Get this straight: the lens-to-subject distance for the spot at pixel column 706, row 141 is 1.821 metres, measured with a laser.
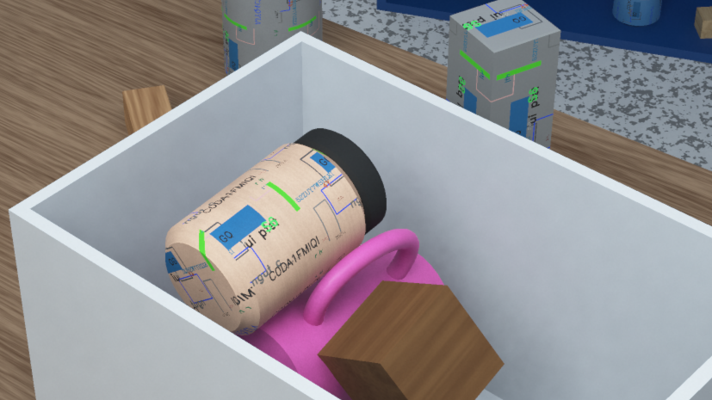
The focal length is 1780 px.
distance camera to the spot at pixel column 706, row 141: 1.821 metres
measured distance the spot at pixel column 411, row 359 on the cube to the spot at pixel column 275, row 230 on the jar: 0.065 metres
